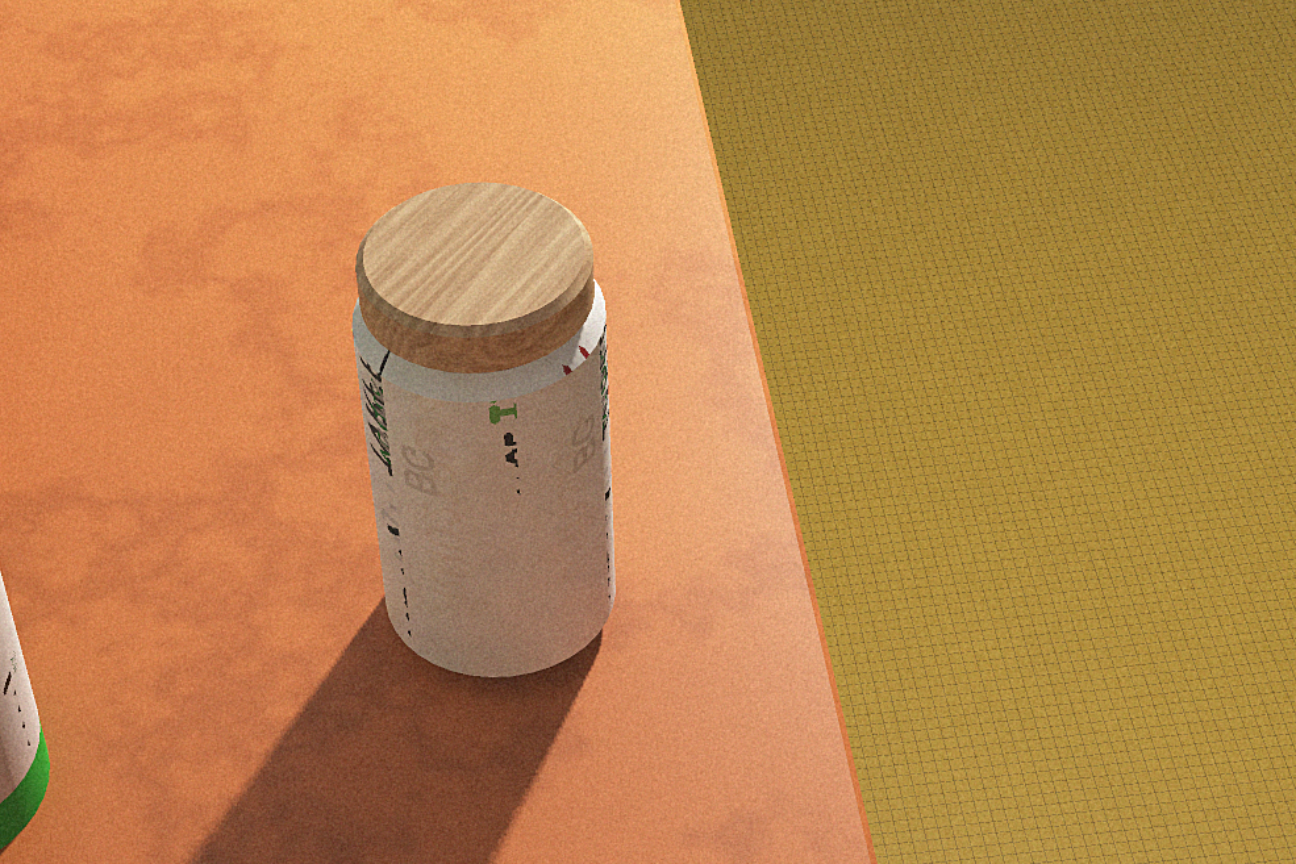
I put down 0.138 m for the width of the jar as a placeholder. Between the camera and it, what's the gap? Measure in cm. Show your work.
True span ~ 5.9 cm
Endpoints: (365, 434), (607, 425)
Apparent span = sqrt((607 - 365)**2 + (434 - 425)**2) = 242 px
Focal length ~ 2720 px
Distance = focal length * true span / apparent span = 2720 * 5.9 / 242 = 66.3 cm
